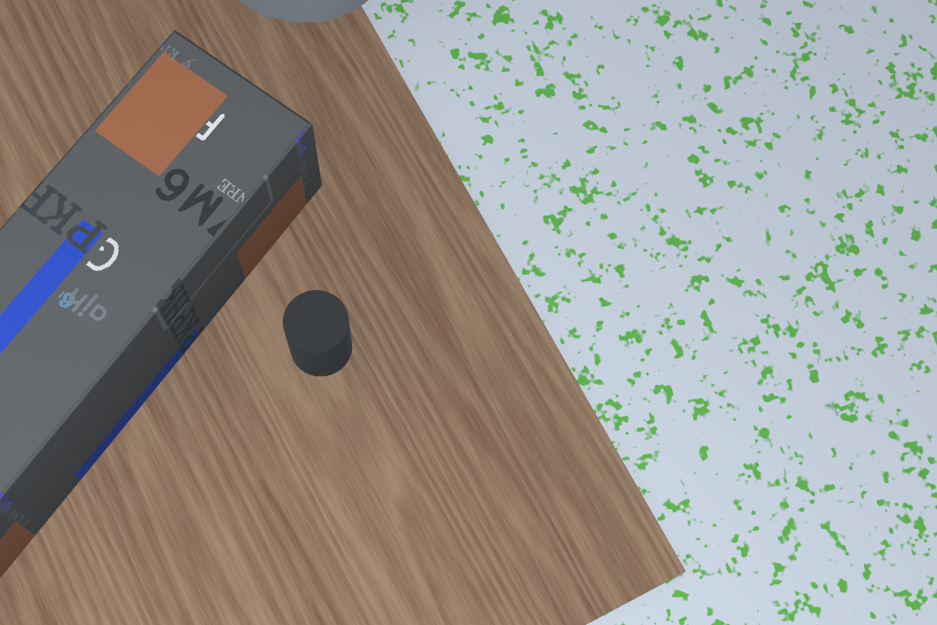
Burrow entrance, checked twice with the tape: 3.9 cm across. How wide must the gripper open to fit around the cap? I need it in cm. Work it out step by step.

Distance from the camera ≈ 35.6 cm
Edges: (286, 341), (348, 325)
Apparent span = √((348 - 286)² + (341 - 325)²) = 64 px
Focal length ≈ 1420 px
True span = distance from the camera · apparent span / focal length = 35.6 · 64 / 1420 = 1.6 cm
